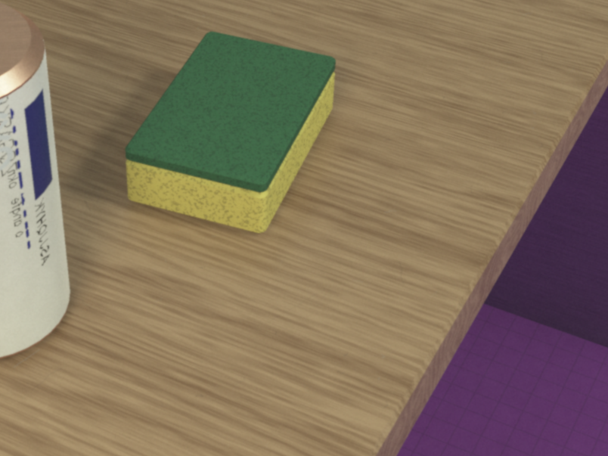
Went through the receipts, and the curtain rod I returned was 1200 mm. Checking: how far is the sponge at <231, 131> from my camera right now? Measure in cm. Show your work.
Actual span ≈ 7.0 cm
Edges: (152, 108), (310, 148)
Span in pixels = √((310 - 152)² + (148 - 108)²) = 163 px
Focal length ≈ 1350 px
Depth = focal length × actual span / span in pixels = 1350 × 7.0 / 163 = 58.0 cm
